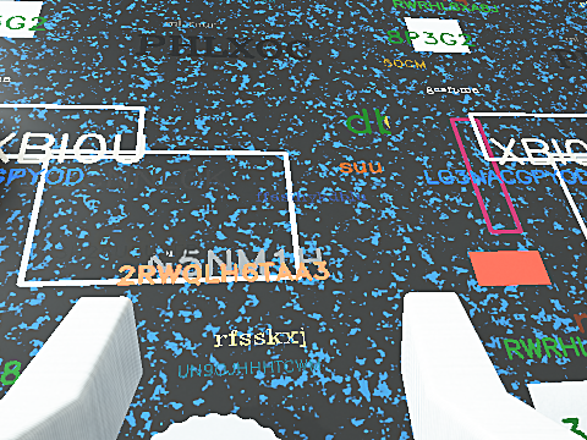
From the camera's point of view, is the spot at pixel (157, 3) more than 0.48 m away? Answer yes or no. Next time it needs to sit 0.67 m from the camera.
no
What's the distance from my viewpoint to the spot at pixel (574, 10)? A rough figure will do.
roughly 0.42 m
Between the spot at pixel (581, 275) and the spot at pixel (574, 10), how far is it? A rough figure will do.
roughly 0.22 m
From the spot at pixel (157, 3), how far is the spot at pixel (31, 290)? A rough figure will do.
roughly 0.2 m
